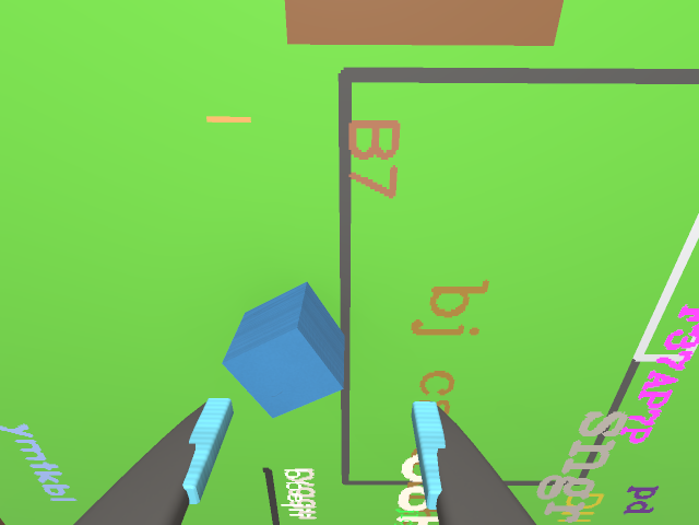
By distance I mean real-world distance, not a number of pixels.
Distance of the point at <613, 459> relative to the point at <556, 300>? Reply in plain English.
roughly 4 inches
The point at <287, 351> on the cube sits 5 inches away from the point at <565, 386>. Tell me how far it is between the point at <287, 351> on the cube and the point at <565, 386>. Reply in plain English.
5 inches
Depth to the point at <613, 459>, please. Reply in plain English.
It's 7 inches away.
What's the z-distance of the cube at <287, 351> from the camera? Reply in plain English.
4 inches from the camera.
